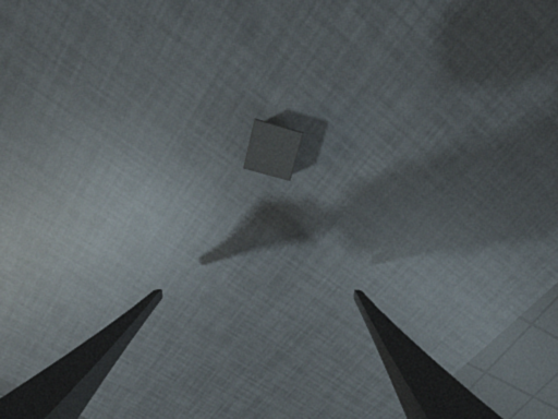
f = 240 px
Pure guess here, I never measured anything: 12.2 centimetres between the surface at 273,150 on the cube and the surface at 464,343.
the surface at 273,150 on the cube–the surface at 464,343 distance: 16.4 centimetres
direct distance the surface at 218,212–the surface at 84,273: 8.3 centimetres
